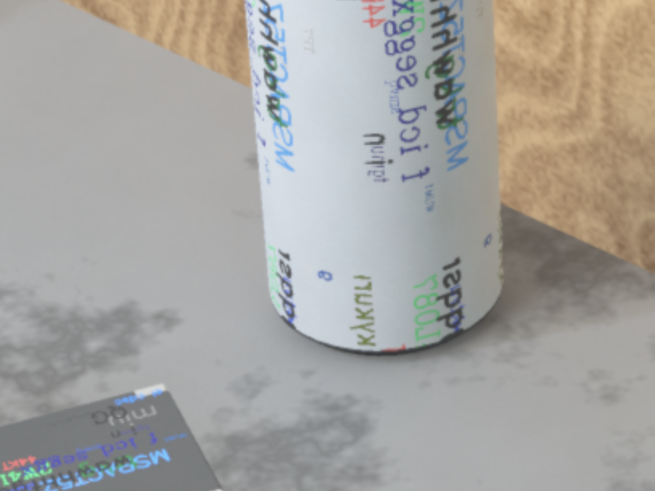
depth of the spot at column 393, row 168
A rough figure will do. 0.89 m.
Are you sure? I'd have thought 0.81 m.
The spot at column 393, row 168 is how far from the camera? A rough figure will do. 0.89 m.
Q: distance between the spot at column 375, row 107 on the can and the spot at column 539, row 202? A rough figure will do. 0.22 m.
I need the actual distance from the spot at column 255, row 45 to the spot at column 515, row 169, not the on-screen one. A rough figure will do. 0.22 m.
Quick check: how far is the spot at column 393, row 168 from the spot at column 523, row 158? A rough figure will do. 0.2 m.
